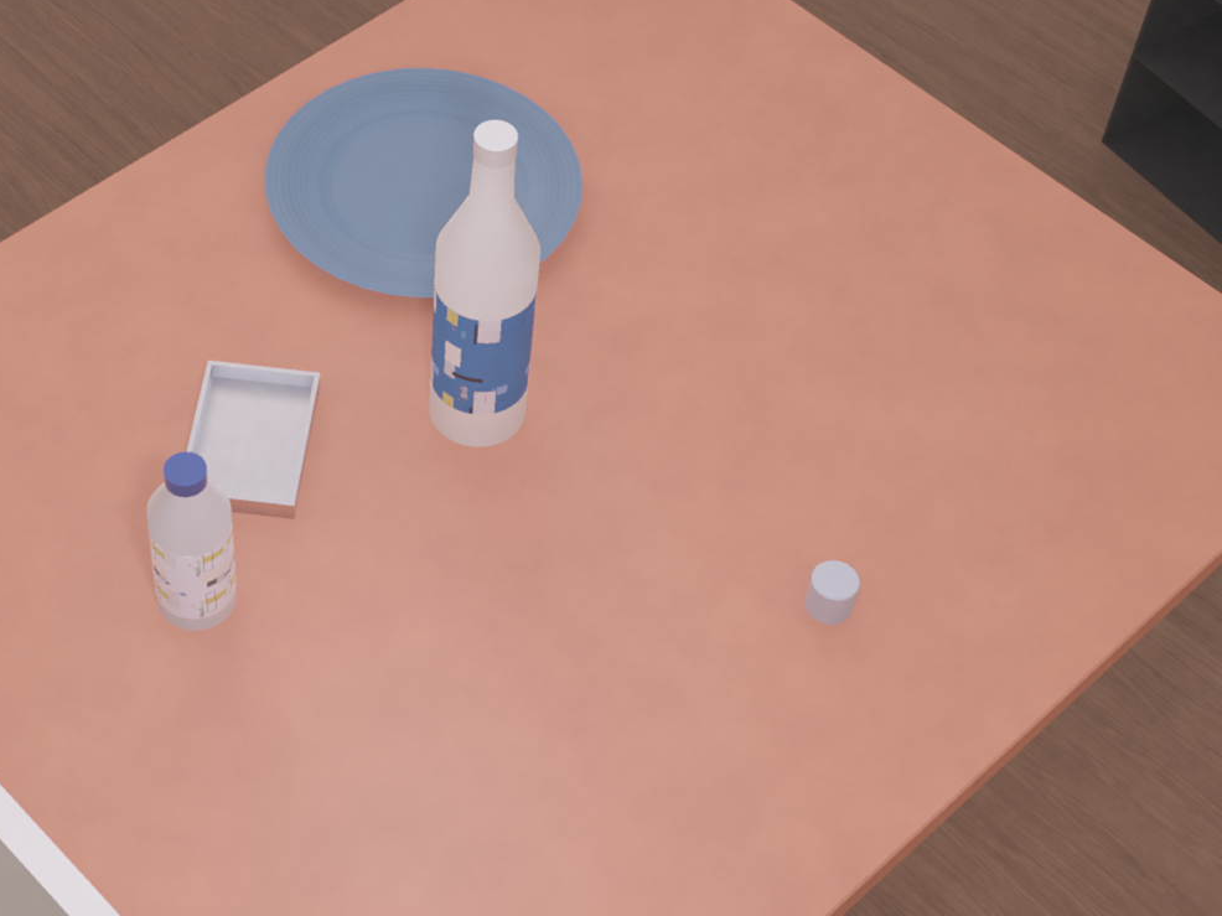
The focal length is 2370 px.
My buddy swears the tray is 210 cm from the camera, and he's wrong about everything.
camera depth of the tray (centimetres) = 184
